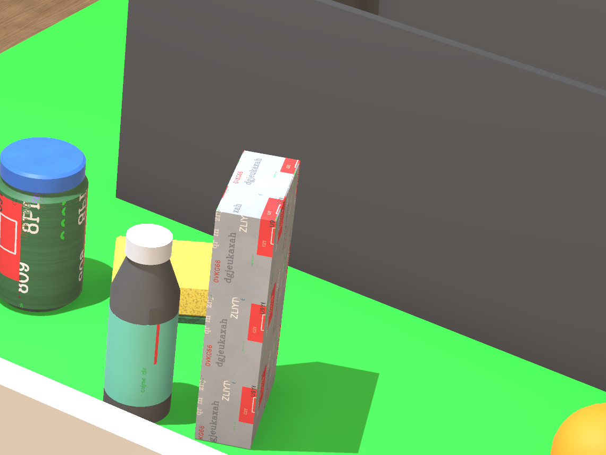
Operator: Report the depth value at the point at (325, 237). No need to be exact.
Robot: About 1.5 metres
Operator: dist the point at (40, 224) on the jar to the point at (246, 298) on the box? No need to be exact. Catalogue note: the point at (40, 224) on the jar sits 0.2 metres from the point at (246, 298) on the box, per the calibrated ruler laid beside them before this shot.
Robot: 0.2 metres
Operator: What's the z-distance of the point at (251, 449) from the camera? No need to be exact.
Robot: About 1.3 metres
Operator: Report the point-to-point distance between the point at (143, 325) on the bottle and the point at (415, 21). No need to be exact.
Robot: About 0.6 metres
